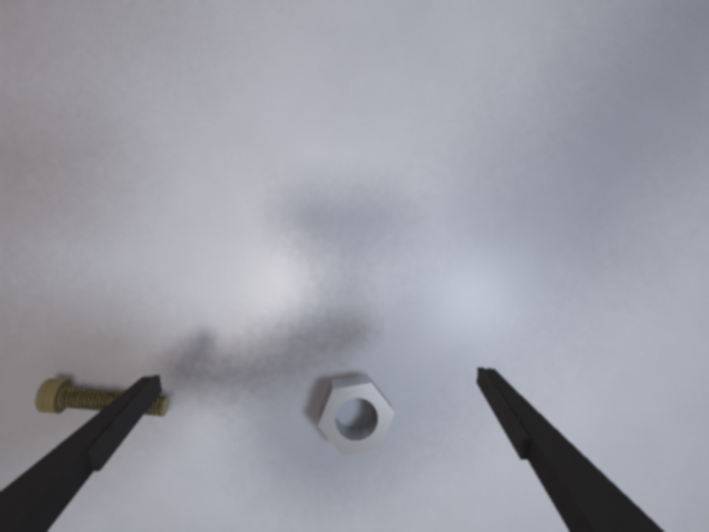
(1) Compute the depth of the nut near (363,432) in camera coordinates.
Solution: 214 millimeters.
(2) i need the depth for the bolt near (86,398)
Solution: 201 millimeters.
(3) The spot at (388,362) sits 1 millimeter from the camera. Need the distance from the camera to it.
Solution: That 1 millimeter doesn't fit this picture. I'd estimate 225 millimeters.
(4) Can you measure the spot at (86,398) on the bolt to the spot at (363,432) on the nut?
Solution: 130 millimeters.
